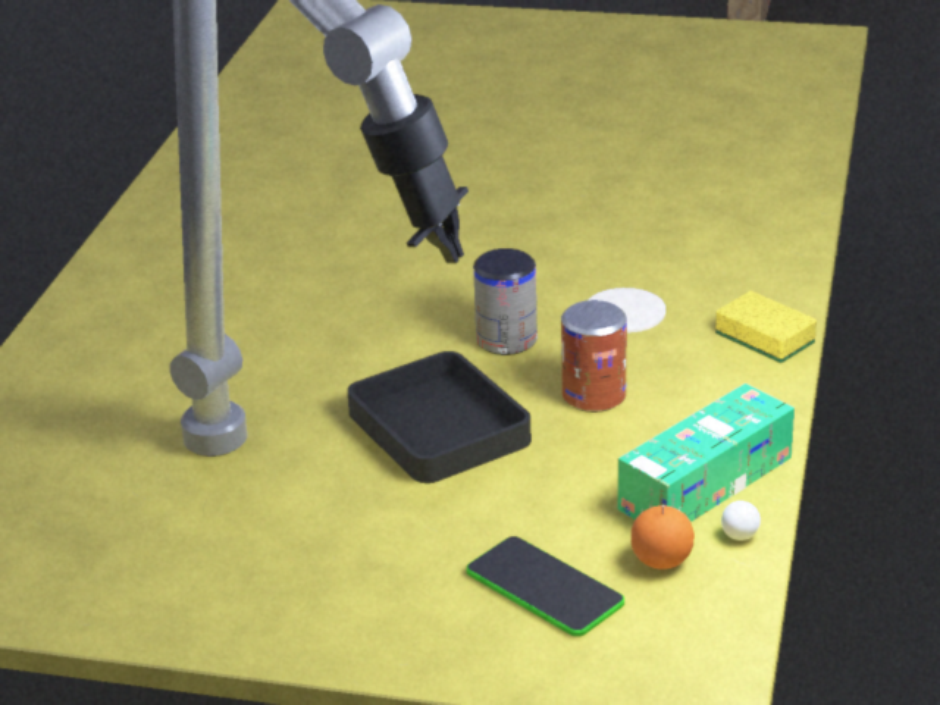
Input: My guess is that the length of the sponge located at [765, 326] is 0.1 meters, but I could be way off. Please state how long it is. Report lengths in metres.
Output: My estimate is 0.11 meters.
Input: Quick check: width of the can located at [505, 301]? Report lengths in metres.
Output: My estimate is 0.07 meters.
